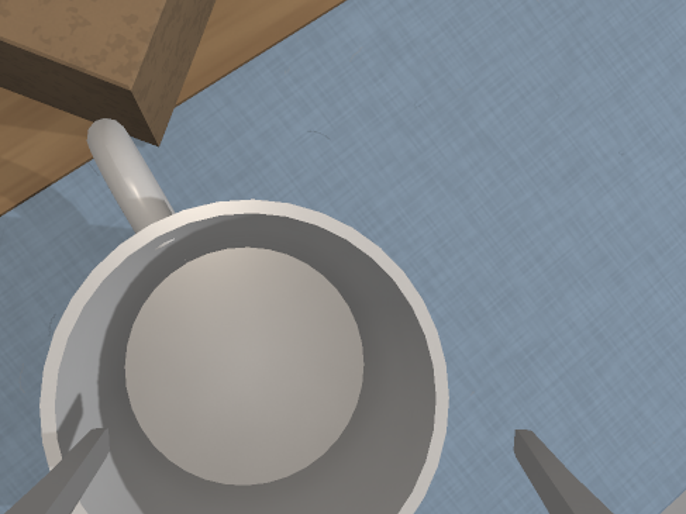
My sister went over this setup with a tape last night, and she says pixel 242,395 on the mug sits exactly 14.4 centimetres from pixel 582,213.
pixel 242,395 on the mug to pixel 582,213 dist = 14.4 centimetres
